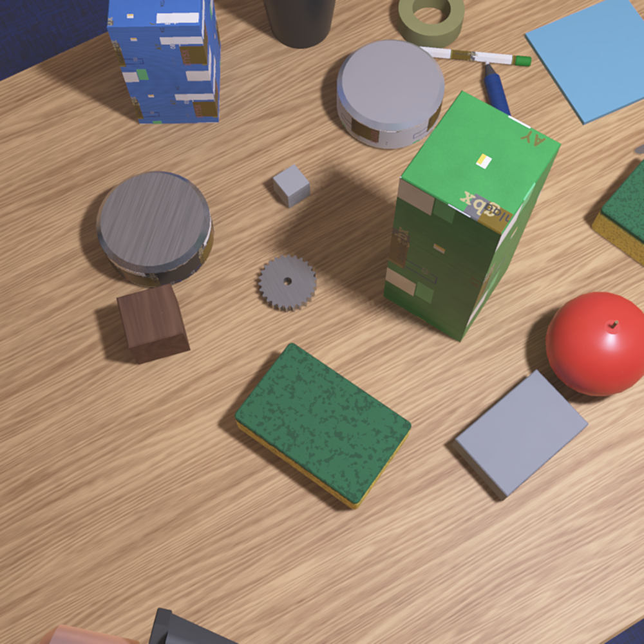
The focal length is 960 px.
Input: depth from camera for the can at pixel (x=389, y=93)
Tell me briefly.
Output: About 748mm.
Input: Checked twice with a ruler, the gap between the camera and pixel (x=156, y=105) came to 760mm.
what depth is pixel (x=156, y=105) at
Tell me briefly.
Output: Based on your figure, 760mm.
